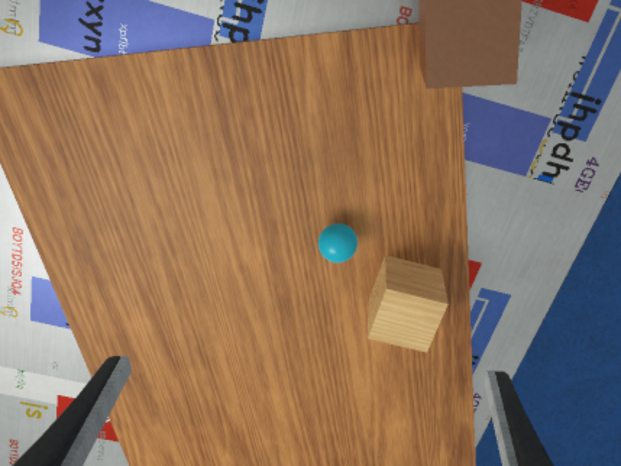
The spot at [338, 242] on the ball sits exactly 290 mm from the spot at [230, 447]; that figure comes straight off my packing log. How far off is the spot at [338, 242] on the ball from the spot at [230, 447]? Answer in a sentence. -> It comes to 290 mm.
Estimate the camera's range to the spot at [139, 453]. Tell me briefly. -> 659 mm from the camera.
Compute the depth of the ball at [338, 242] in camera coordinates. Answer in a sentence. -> That's 480 mm.
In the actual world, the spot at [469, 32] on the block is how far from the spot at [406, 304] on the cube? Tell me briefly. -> Straight line: 213 mm.
